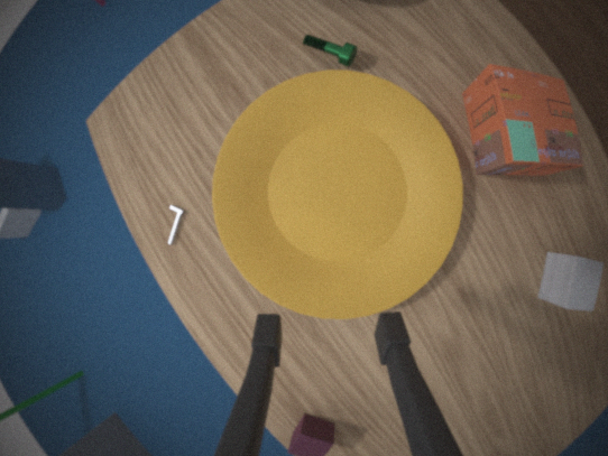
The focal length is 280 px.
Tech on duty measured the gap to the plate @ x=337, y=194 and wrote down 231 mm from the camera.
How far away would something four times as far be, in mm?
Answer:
924 mm
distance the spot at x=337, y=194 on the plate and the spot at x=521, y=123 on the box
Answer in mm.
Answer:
165 mm
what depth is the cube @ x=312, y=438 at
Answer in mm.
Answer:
206 mm
